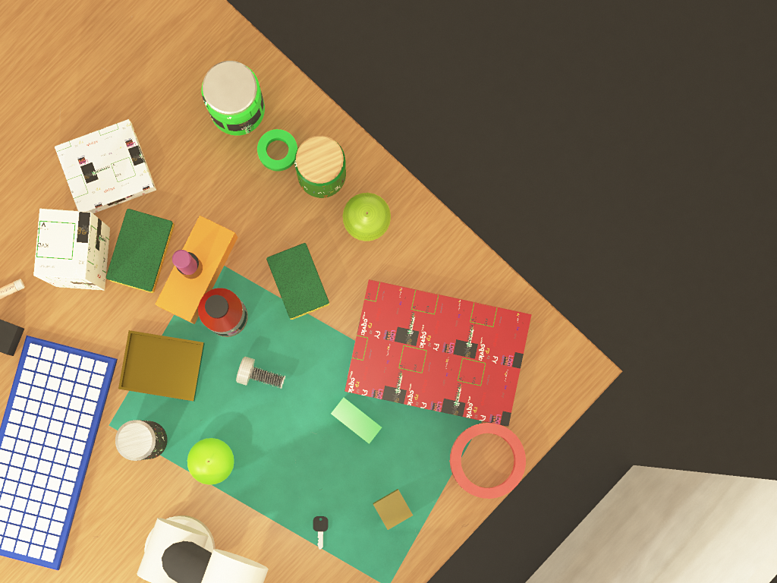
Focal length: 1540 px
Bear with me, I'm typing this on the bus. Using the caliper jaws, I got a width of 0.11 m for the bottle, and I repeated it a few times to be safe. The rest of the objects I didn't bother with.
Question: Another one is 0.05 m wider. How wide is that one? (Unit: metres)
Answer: 0.16 m

